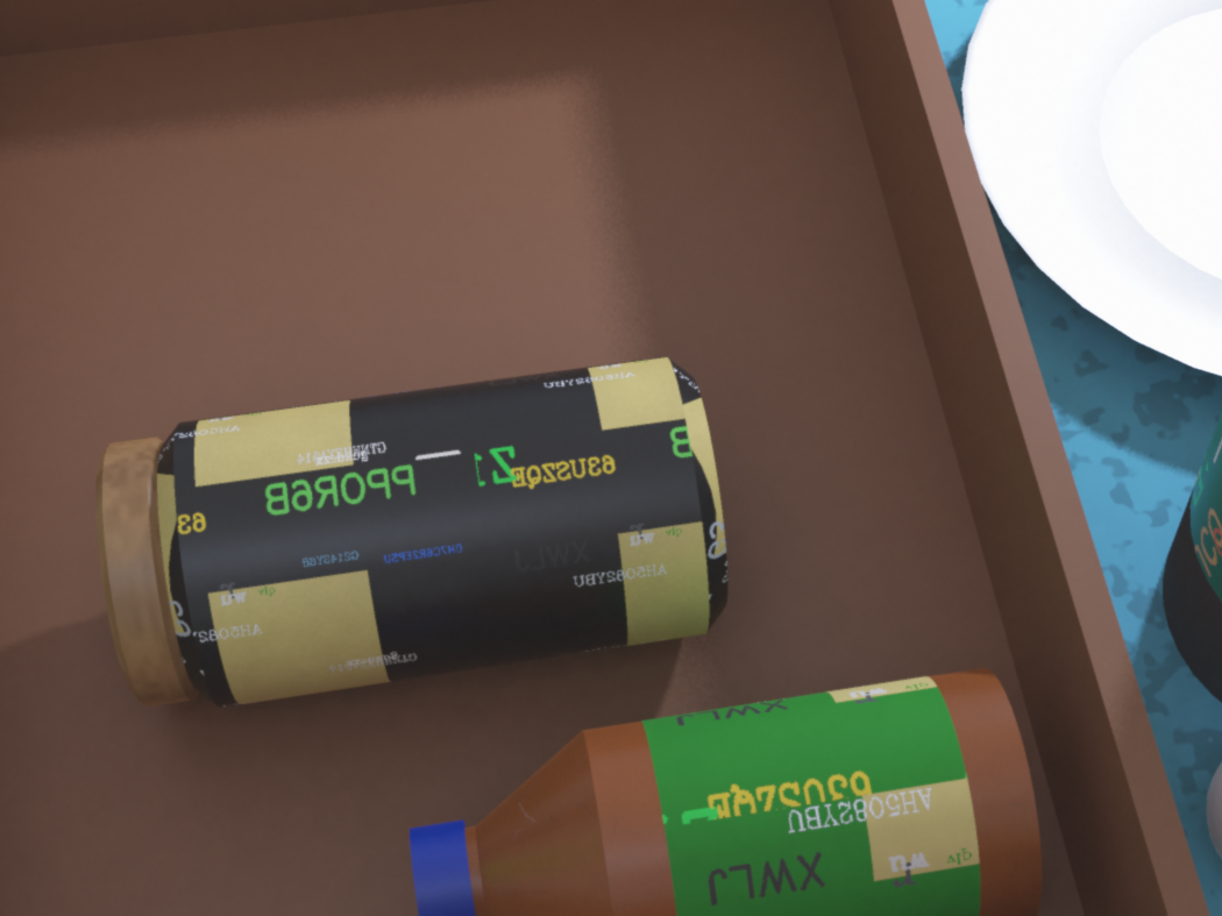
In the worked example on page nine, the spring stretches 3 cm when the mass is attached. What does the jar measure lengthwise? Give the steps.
Distance ≈ 54.0 cm
Edges: (103, 578), (718, 490)
Apparent size = √((718 − 103)² + (578 − 490)²) = 621 px
Focal length ≈ 2180 px
Actual size = distance × apparent size ÷ focal length = 54.0 × 621 ÷ 2180 = 15.4 cm
